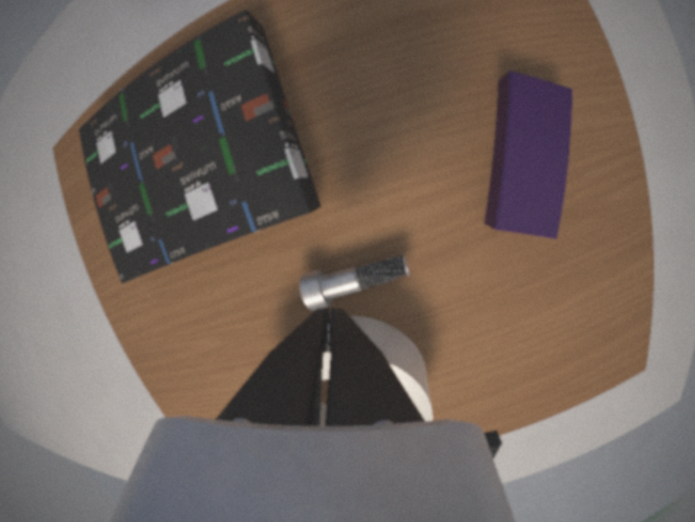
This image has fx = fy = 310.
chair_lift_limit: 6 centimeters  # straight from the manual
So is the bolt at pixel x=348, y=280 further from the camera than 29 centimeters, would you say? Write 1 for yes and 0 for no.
0
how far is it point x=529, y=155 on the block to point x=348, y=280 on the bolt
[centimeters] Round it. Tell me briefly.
roughly 13 centimeters
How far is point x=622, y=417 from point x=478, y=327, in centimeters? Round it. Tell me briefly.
~24 centimeters
